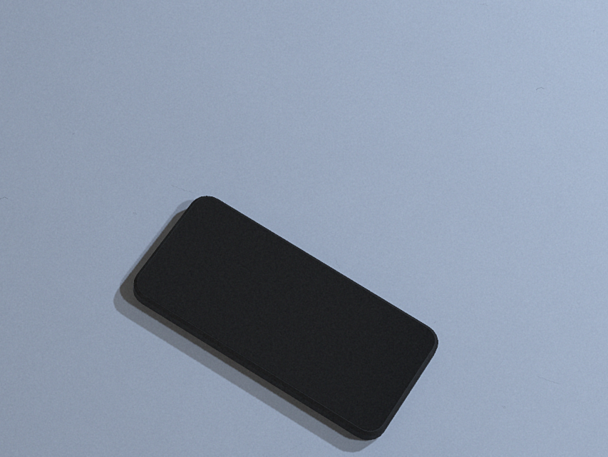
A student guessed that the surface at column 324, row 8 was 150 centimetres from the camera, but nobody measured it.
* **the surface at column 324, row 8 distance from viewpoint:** 108.1 centimetres
